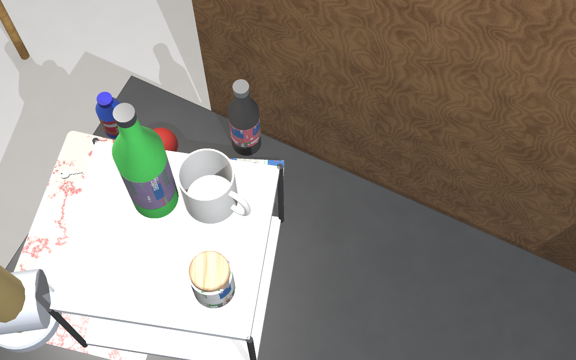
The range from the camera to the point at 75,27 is 2.77m.
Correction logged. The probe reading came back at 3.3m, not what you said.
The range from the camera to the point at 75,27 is 3.3m.
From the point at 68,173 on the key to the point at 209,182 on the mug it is 0.51m.
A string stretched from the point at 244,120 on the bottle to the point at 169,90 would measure 1.33m.
